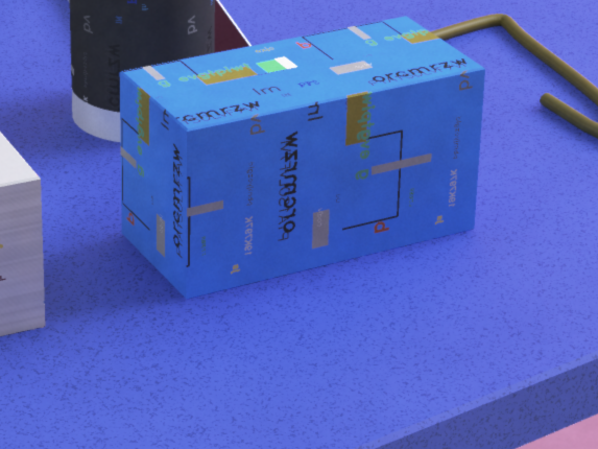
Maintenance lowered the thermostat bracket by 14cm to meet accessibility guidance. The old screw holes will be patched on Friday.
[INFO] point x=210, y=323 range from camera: 85cm
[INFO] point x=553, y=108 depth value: 102cm
